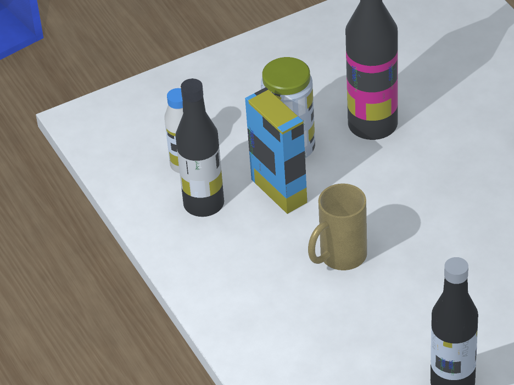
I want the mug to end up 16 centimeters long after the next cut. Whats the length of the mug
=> About 12 centimeters.
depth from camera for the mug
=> About 268 centimeters.
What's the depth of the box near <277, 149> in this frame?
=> About 274 centimeters.
